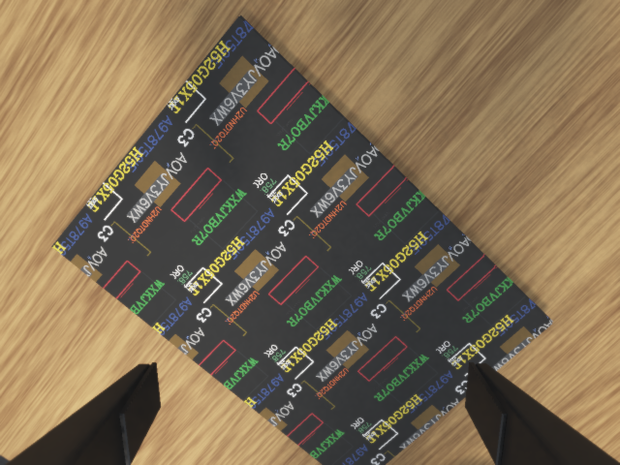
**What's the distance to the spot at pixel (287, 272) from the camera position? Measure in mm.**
229 millimetres

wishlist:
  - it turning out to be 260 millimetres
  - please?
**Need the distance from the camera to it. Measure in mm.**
229 millimetres

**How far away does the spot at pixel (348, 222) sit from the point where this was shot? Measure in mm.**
222 millimetres

